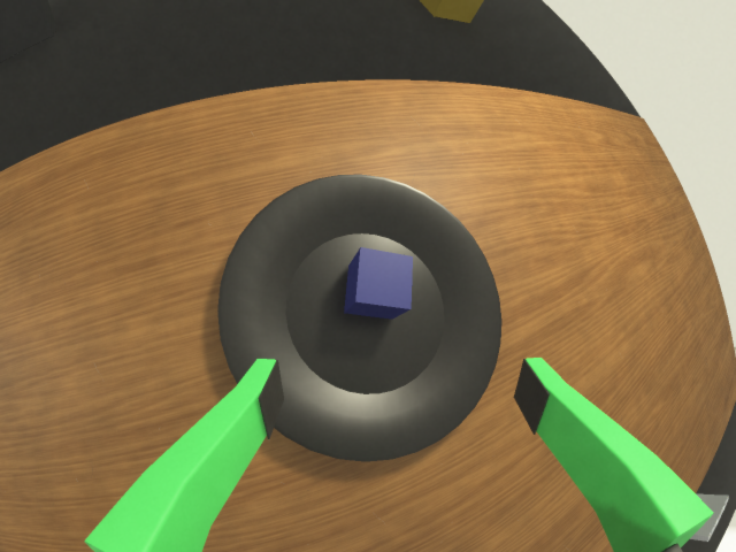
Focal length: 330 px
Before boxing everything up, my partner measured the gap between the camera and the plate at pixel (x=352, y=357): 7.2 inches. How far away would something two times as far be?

14.4 inches.

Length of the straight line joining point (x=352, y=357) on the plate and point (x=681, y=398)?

16.9 inches.

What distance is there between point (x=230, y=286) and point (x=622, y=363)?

13.3 inches.

